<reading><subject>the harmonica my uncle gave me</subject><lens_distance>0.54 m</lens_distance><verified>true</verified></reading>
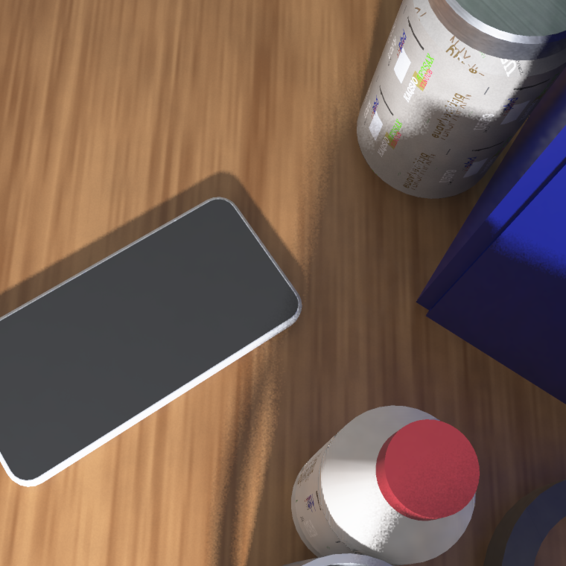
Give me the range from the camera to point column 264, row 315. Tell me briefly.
Estimated at 0.417 m.
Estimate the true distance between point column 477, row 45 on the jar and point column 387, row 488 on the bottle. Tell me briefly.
Around 0.171 m, point to point.
